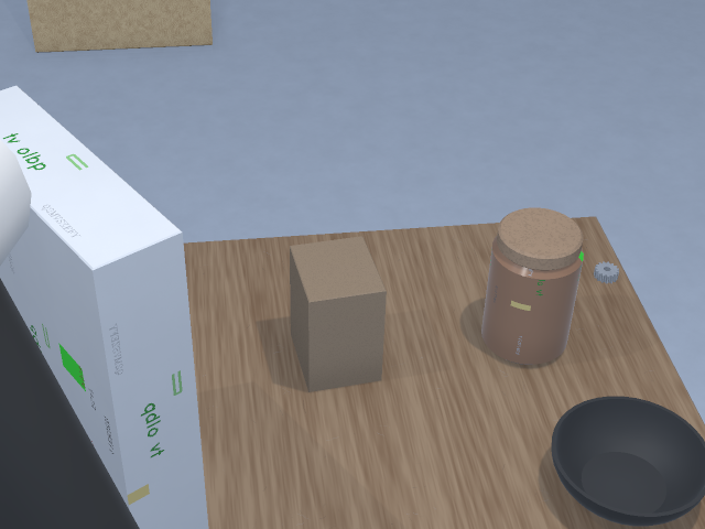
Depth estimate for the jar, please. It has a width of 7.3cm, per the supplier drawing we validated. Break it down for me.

True size = 7.3 cm, as given
Opposite edges: (488, 278), (577, 293)
Apparent size = √((577 − 488)² + (293 − 278)²) = 90 px
Focal length ≈ 1120 px
Depth = focal length × true size / apparent size = 1120 × 7.3 / 90 = 90.8 cm
